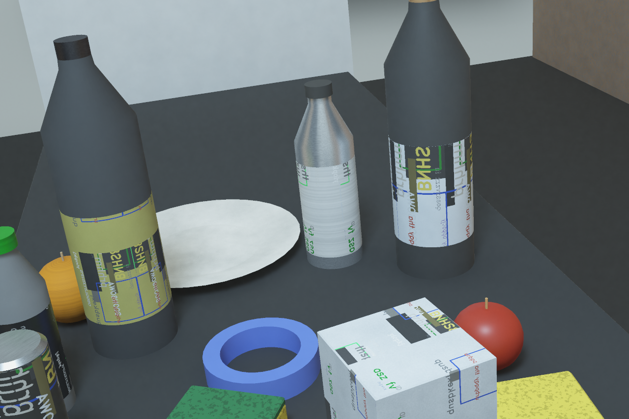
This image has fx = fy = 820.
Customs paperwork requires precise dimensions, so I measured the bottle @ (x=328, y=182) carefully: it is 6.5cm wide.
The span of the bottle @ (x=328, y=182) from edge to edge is 6.5cm.
